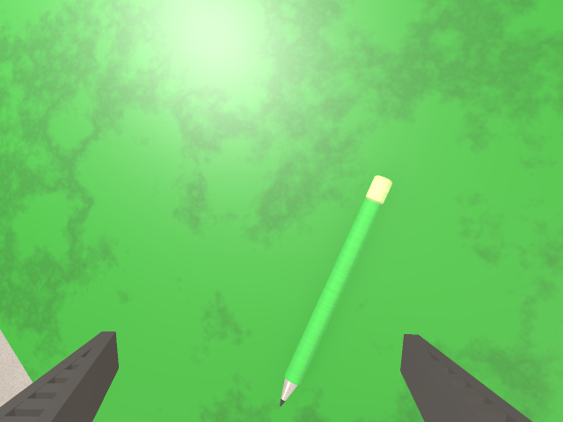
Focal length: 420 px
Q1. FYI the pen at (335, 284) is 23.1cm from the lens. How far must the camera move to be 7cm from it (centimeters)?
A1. 16.1cm

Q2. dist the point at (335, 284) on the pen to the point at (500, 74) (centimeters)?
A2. ~14cm

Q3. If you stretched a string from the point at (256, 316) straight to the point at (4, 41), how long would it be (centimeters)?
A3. ~28.3cm

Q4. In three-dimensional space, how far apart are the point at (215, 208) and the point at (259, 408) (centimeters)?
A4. ~12.3cm

